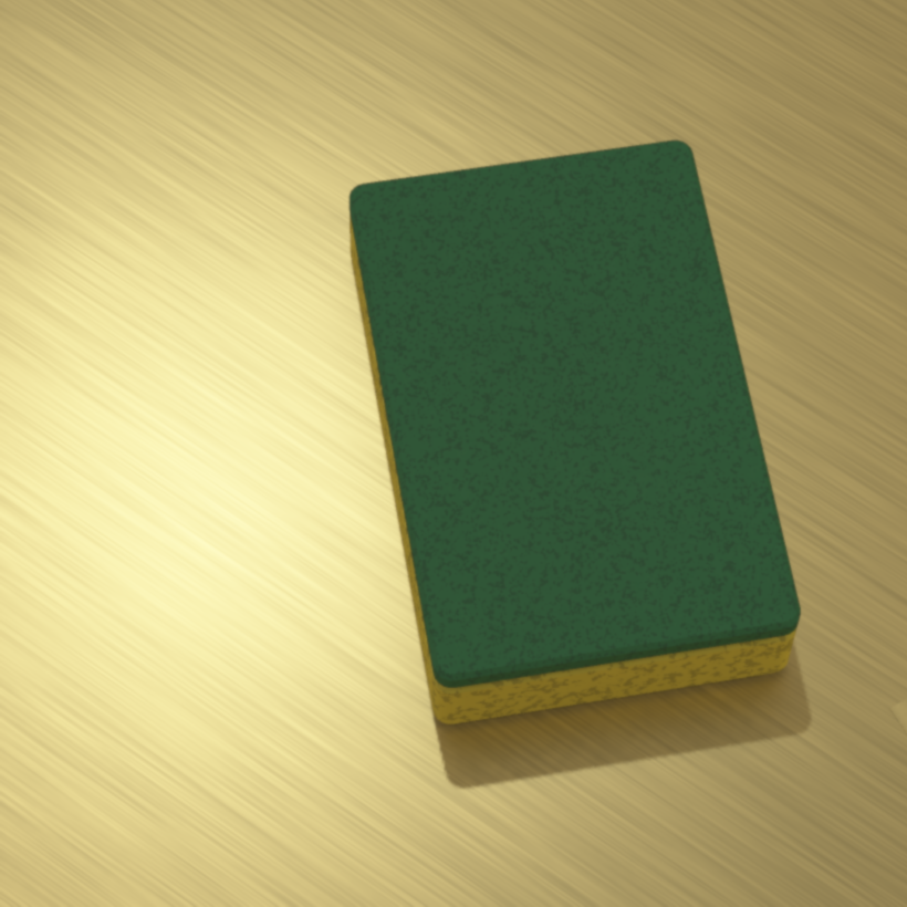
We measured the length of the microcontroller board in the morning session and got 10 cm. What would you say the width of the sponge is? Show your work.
Depth ≈ 68.2 cm
Endpoints: (387, 460), (748, 395)
Size in the image = √((748 − 387)² + (460 − 395)²) = 367 px
Focal length ≈ 3350 px
Physical size = depth × size in the image / focal length = 68.2 × 367 / 3350 = 7.5 cm
